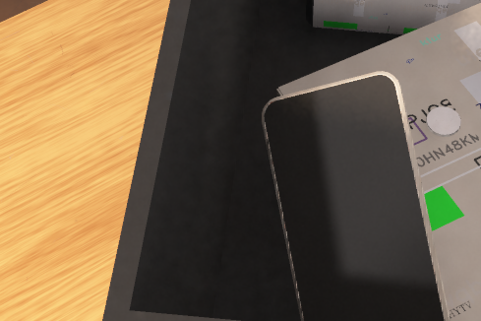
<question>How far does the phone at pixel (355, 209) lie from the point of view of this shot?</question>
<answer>453 millimetres</answer>
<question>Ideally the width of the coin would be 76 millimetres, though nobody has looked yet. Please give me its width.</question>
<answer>19 millimetres</answer>
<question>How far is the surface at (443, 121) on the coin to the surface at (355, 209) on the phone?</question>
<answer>96 millimetres</answer>
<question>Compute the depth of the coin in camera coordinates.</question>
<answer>519 millimetres</answer>
